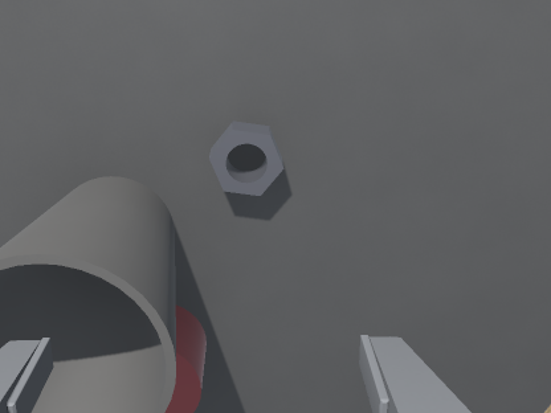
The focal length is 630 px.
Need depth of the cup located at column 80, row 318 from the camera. around 0.252 metres
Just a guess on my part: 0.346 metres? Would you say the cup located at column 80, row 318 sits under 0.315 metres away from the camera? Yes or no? yes
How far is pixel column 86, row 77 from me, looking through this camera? around 0.245 metres
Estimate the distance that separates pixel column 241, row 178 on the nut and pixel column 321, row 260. around 0.054 metres
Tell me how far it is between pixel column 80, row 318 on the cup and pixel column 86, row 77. around 0.096 metres
